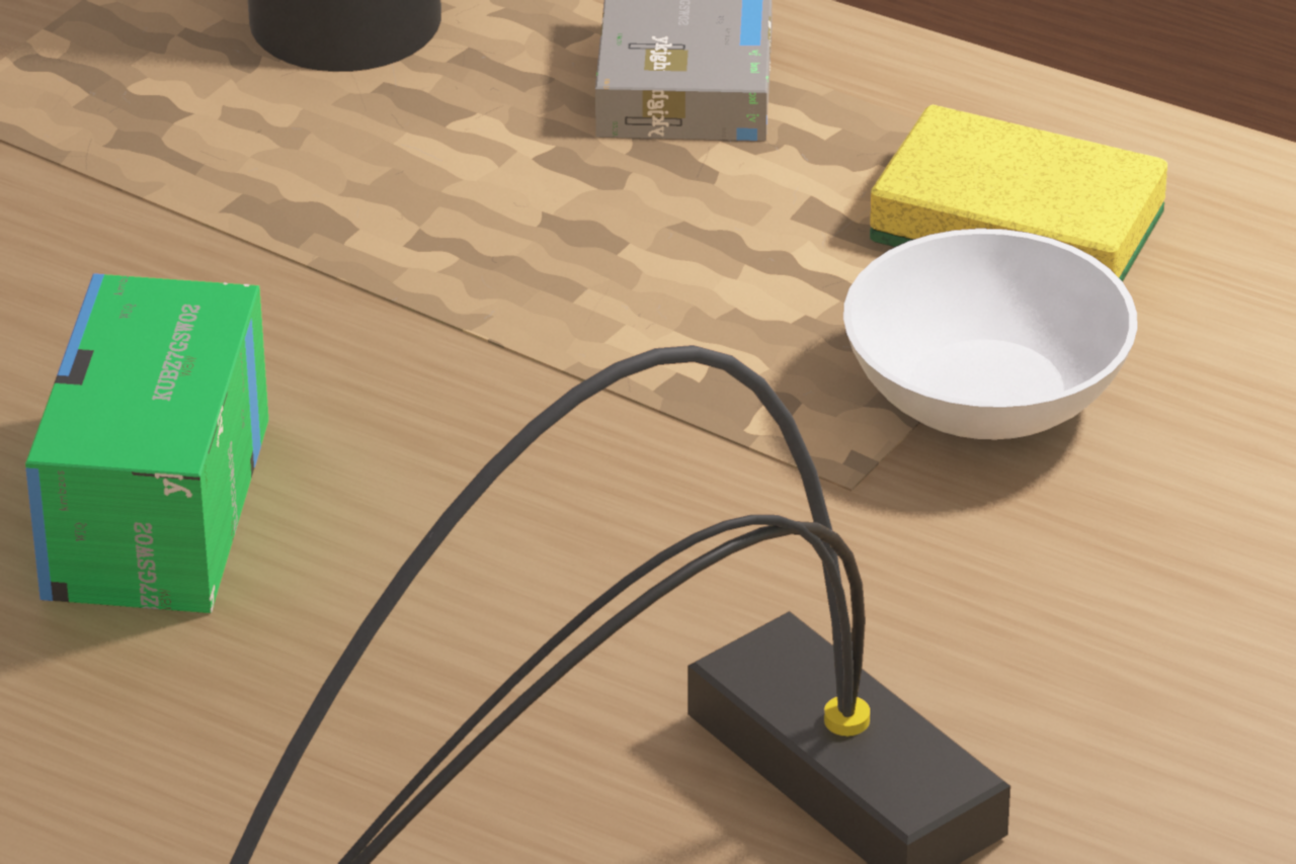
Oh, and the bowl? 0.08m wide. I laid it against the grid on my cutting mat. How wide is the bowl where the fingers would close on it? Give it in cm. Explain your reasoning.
True size ≈ 8.0 cm (given)
So the width is 8.0 cm.
